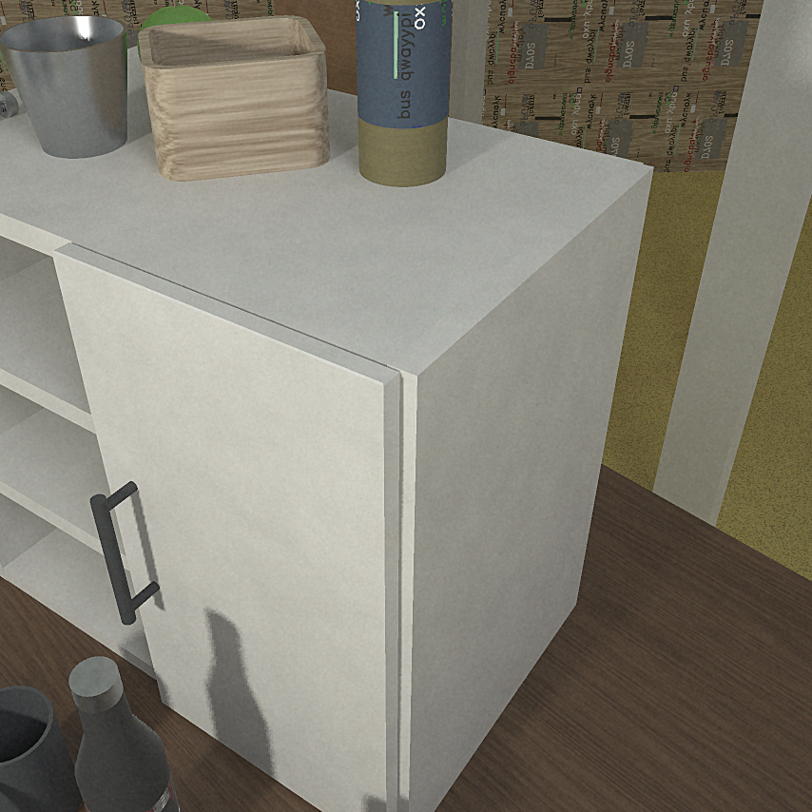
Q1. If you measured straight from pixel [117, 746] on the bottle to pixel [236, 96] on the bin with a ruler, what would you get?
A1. 16.8 inches

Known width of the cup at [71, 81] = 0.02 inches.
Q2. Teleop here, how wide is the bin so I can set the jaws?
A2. 4.6 inches

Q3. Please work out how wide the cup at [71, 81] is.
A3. I think there's been a mix-up: it looks like 2.9 inches, not 0.02 inches.

